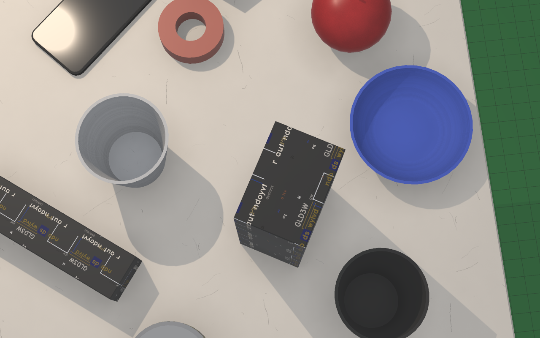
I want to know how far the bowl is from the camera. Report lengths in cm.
Approx. 87.4 cm.
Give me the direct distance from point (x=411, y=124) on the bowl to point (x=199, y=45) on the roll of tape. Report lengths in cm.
Approx. 23.4 cm.
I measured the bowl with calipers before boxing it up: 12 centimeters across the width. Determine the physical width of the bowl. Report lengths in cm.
12 cm.
